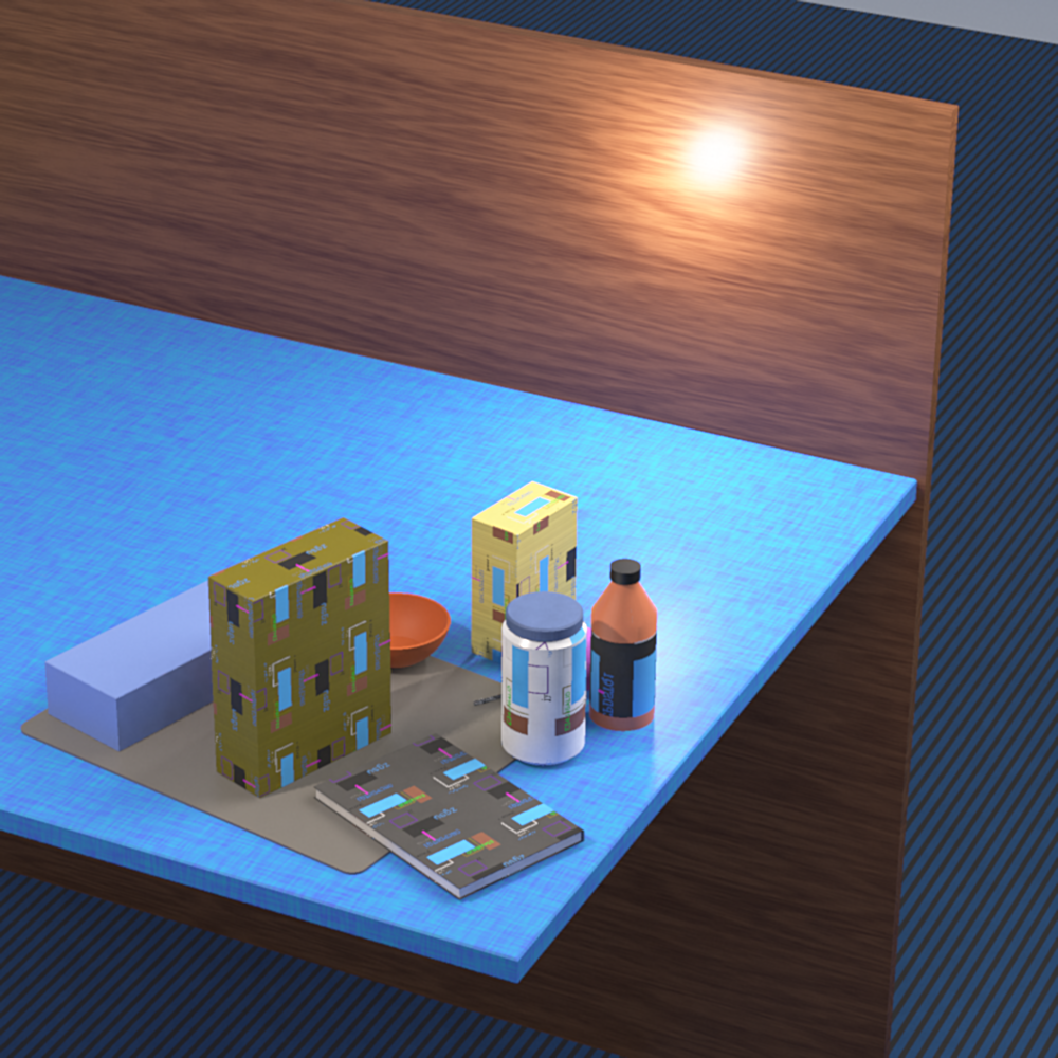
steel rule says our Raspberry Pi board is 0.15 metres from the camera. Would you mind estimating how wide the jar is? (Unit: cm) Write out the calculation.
Depth: about 318.3 cm
Opposite edges: (501, 677), (585, 678)
Span in the image = sqrt((585 - 501)^2 + (678 - 677)^2) = 84 px
Focal length: about 3380 px
Real span = depth * span in the image / focal length = 318.3 * 84 / 3380 = 7.9 cm
